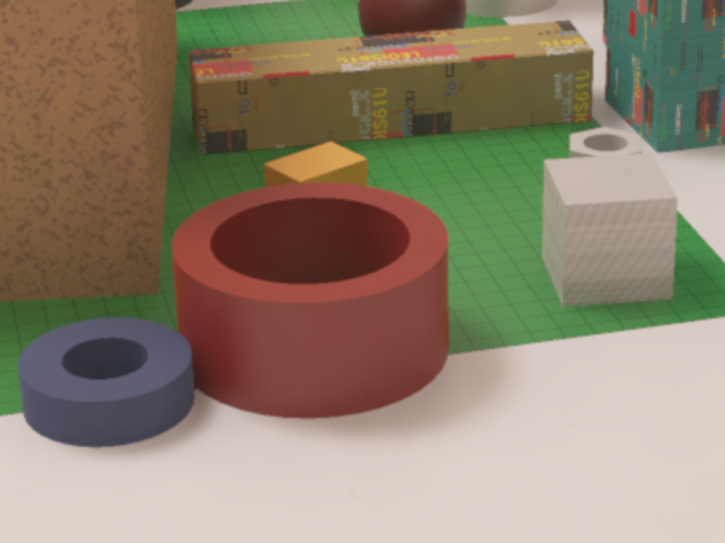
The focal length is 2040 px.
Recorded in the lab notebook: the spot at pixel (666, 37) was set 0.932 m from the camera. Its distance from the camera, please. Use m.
0.932 m
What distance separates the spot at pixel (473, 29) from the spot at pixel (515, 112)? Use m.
0.051 m
